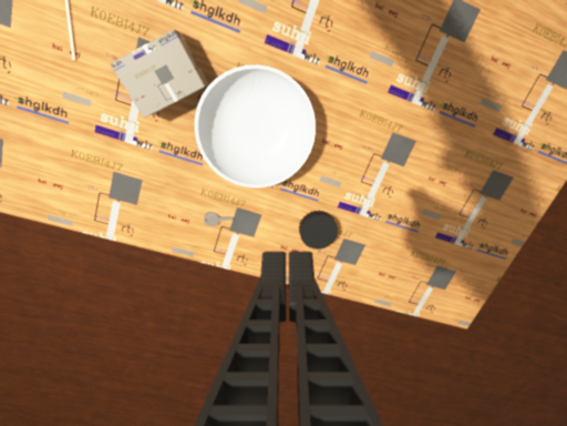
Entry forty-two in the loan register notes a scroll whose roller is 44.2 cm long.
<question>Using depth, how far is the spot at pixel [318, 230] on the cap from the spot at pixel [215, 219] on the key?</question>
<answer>Roughly 13.9 cm.</answer>
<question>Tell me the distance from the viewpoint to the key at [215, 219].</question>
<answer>Its depth is about 46.4 cm.</answer>
